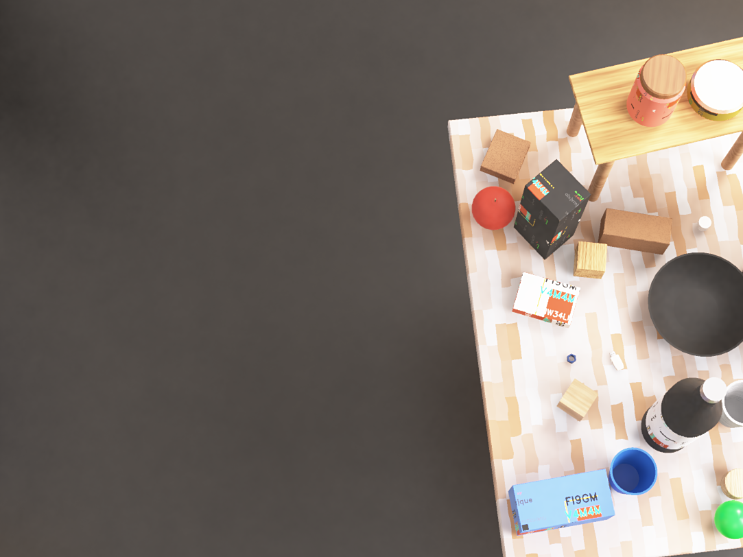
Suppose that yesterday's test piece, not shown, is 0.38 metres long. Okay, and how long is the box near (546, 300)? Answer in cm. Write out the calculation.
Depth ≈ 190.5 cm
Edge pixels: (517, 291), (574, 308)
Apparent size = sqrt((574 - 517)^2 + (308 - 291)^2) = 59 px
Focal length ≈ 1260 px
True size = depth * apparent size / focal length = 190.5 * 59 / 1260 = 8.9 cm
